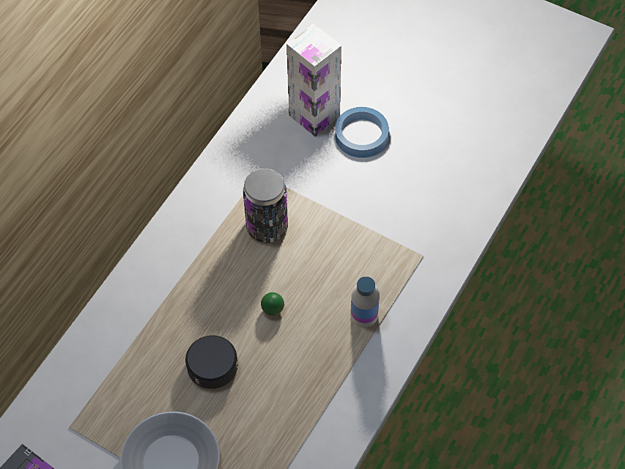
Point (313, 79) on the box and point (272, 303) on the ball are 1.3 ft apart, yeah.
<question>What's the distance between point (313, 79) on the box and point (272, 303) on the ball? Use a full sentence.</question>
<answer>Measured point to point, point (313, 79) on the box and point (272, 303) on the ball are 1.3 ft apart.</answer>
